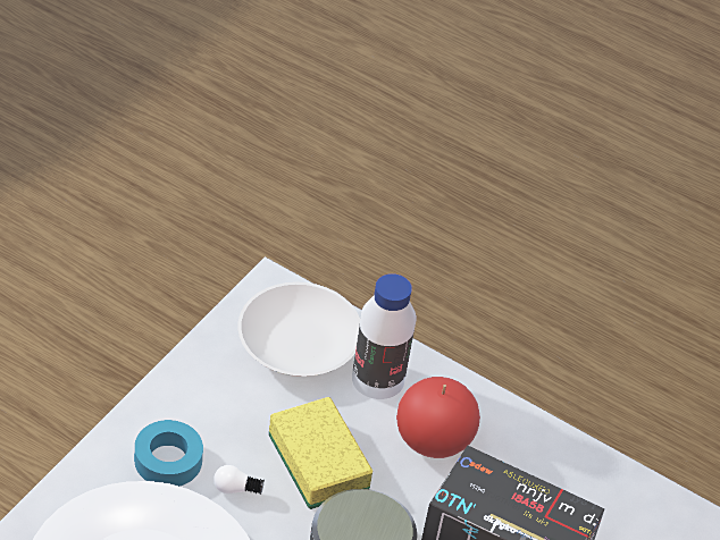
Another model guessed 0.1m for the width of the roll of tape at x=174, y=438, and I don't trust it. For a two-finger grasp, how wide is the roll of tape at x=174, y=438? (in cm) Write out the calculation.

Distance from the camera ≈ 165.8 cm
Edges: (134, 445), (201, 457)
Apparent span = √((201 - 134)² + (457 - 445)²) = 68 px
Focal length ≈ 1970 px
Physical span = distance from the camera · apparent span / focal length = 165.8 · 68 / 1970 = 5.7 cm
